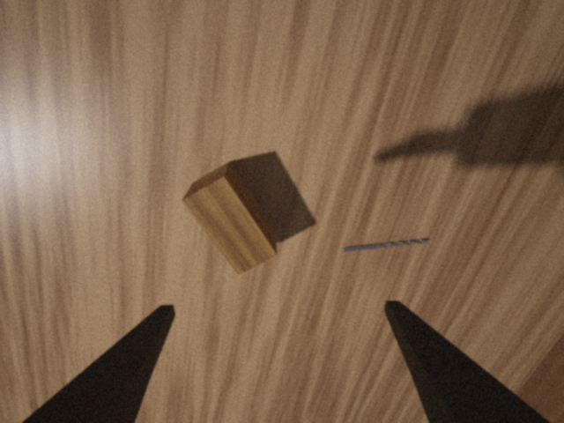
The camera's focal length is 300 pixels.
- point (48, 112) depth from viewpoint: 165 millimeters
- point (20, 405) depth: 258 millimeters
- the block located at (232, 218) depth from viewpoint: 165 millimeters
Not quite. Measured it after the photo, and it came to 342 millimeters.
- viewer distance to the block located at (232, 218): 342 millimeters
